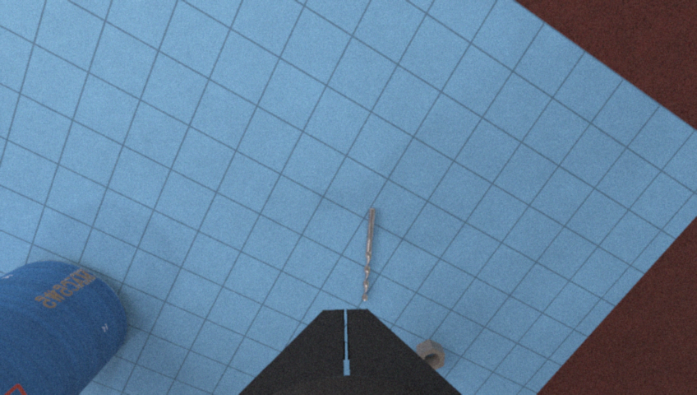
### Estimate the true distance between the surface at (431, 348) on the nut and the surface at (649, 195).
Approximately 15.4 cm.

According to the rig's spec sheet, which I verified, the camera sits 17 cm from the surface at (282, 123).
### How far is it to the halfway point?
8.5 cm.

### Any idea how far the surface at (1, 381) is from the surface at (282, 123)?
Approximately 15.7 cm.

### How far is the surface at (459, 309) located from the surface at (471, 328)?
Approximately 1.7 cm.

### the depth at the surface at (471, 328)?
Approximately 20.9 cm.

